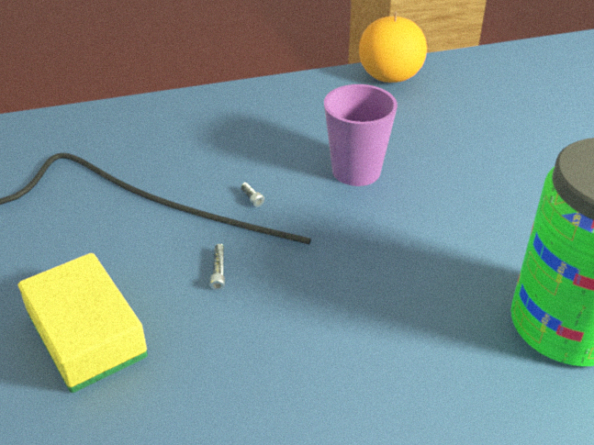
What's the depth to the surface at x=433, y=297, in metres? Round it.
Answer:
Around 0.6 m
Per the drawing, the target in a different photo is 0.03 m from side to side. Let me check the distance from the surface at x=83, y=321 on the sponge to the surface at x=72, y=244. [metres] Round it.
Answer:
Around 0.13 m
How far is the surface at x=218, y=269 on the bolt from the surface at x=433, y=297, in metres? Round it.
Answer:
Around 0.18 m
